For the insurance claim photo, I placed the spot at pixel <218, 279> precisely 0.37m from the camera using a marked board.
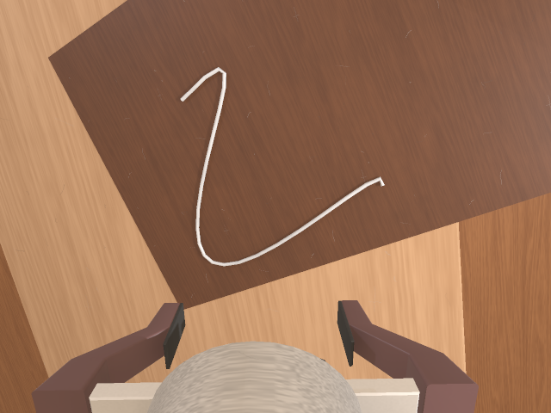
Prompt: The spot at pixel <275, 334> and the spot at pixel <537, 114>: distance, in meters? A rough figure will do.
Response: 0.29m

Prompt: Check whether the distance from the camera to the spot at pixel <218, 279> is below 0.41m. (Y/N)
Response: Y

